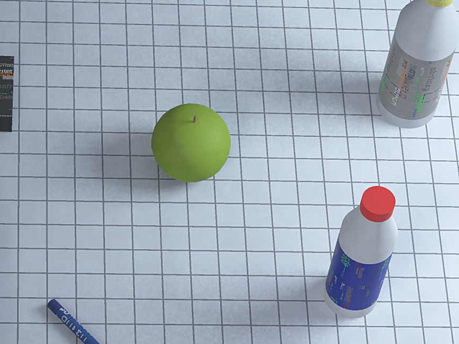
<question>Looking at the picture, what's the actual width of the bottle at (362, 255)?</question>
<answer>Approximately 5 cm</answer>
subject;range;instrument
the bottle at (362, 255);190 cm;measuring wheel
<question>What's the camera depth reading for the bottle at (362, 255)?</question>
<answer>190 cm</answer>
